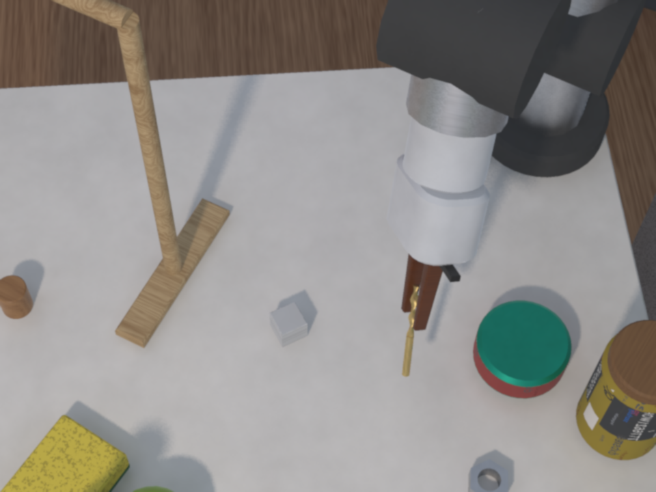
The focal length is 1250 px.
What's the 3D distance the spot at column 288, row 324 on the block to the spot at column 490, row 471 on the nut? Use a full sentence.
A string stretched from the spot at column 288, row 324 on the block to the spot at column 490, row 471 on the nut would measure 8.7 inches.

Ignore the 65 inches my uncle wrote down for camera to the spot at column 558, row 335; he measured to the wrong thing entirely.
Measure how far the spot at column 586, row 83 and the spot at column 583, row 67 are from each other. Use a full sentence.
The Euclidean distance from the spot at column 586, row 83 to the spot at column 583, row 67 measures 0.8 inches.

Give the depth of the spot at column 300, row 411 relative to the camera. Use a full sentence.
Seen from the camera, the spot at column 300, row 411 lies at a depth of 44 inches.

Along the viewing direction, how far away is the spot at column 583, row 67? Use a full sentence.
The scene depth at the spot at column 583, row 67 is 43.2 inches.

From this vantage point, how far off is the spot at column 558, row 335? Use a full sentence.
The spot at column 558, row 335 is at a depth of 44.1 inches.

